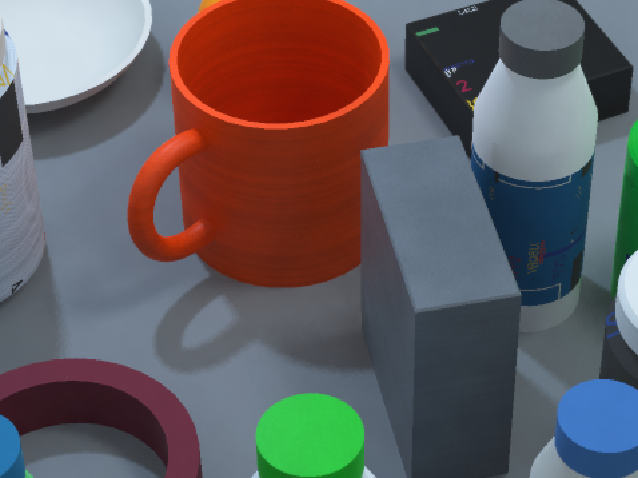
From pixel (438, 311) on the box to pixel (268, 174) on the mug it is 12.4 centimeters.
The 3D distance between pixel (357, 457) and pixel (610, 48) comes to 37.4 centimeters.
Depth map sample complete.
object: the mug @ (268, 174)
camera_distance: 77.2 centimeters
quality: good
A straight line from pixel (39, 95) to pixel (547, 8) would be 27 centimeters long.
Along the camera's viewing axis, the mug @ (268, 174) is 77.2 centimeters out.
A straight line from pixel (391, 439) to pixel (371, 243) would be 7.6 centimeters long.
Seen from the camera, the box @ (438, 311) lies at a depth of 67.5 centimeters.
